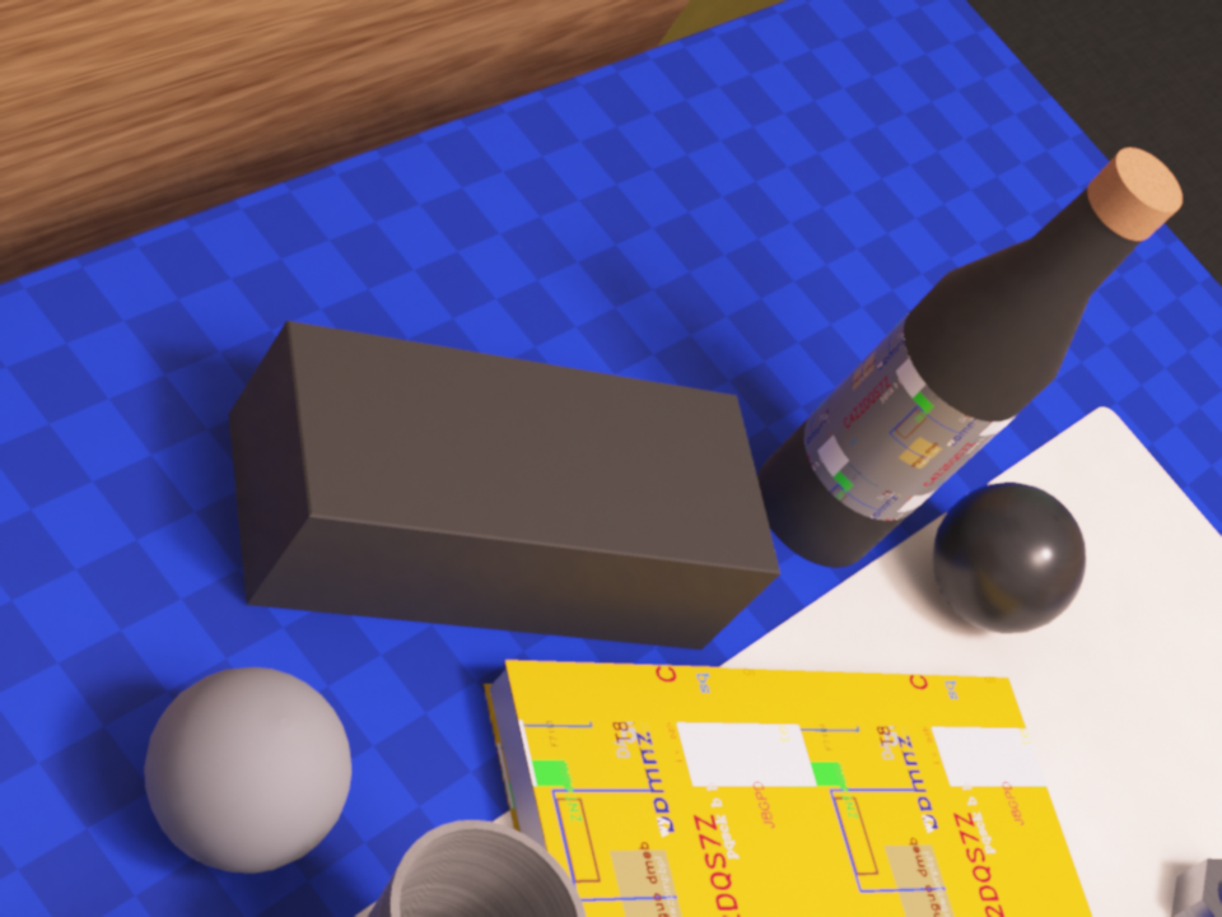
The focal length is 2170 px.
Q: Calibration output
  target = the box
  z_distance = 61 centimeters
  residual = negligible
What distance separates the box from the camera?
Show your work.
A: Distance = 61.0 cm (given)
Answer: 61.0 cm
